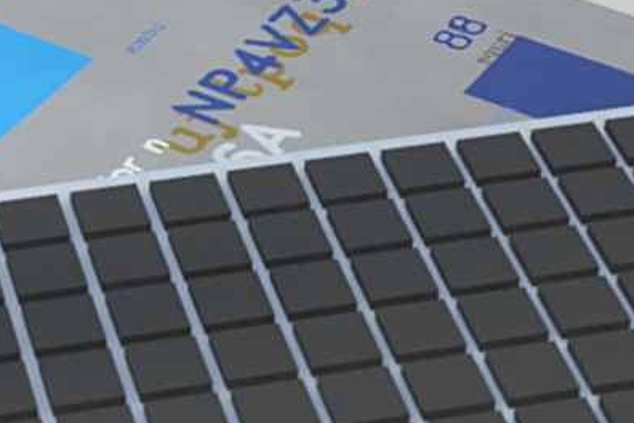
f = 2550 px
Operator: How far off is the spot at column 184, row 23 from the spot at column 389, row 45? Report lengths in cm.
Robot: 5.5 centimetres
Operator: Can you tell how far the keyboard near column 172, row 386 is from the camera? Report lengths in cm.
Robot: 54.2 centimetres
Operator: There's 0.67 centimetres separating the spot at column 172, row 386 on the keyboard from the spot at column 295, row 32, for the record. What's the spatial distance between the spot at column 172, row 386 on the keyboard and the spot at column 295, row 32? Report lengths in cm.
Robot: Roughly 16.9 centimetres. The 0.67 centimetres figure must have the wrong number or unit.
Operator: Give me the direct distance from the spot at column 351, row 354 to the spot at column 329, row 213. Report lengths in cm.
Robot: 5.1 centimetres
